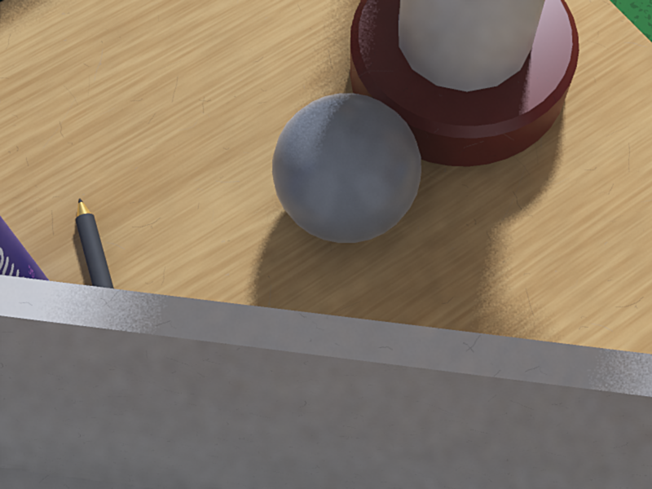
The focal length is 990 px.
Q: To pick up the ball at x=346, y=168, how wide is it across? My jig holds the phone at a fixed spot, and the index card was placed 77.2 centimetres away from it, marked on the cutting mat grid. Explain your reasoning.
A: Depth ≈ 42.9 cm
Opposite edges: (294, 220), (399, 115)
Apparent size = √((399 - 294)² + (220 - 115)²) = 148 px
Physical size = depth × apparent size / focal length = 42.9 × 148 / 990 = 6.4 cm
